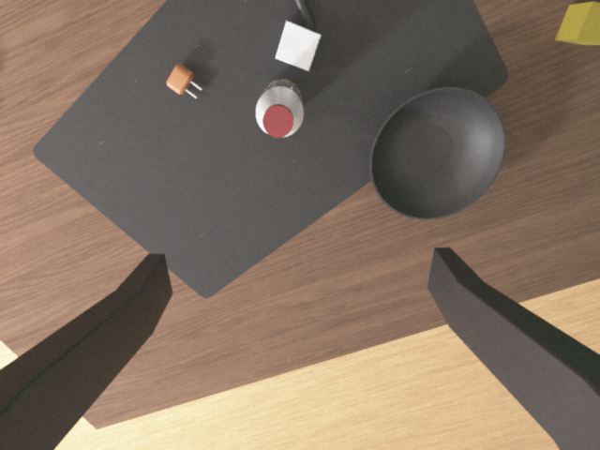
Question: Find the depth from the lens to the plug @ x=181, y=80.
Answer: 452 millimeters

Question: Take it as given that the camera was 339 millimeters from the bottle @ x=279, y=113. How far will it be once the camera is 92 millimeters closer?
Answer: 247 millimeters

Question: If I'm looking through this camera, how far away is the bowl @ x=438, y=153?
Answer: 519 millimeters

